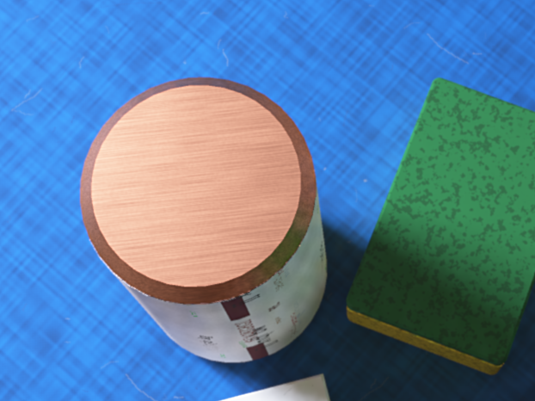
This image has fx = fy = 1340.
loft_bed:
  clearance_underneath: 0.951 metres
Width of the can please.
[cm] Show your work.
Distance ≈ 37.2 cm
Endpoints: (130, 291), (304, 138)
Size in the image = √((304 − 130)² + (291 − 138)²) = 232 px
Actual size = distance × size in the image ÷ focal length = 37.2 × 232 ÷ 1340 = 6.4 cm
